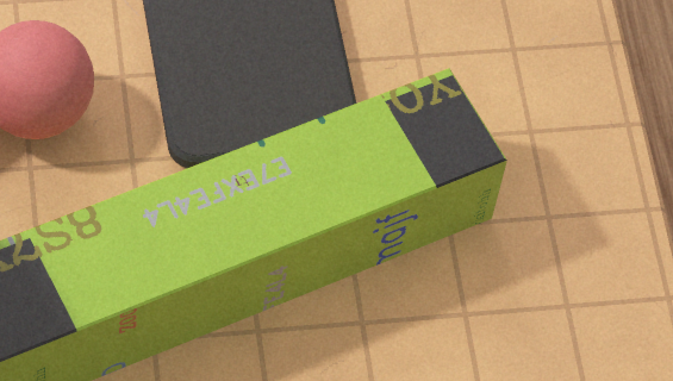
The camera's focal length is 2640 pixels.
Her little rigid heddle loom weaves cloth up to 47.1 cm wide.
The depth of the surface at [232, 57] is 97.8 cm.
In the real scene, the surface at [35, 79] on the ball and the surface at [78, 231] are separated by 6.5 cm, point to point.
